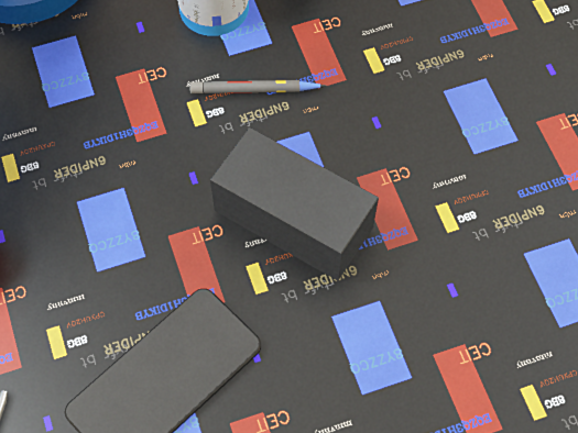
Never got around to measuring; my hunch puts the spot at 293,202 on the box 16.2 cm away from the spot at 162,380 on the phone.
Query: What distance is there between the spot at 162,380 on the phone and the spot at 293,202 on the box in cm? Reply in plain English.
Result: Close to 17.6 cm.
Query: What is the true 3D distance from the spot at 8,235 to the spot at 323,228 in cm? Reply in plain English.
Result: That's roughly 27.5 cm.
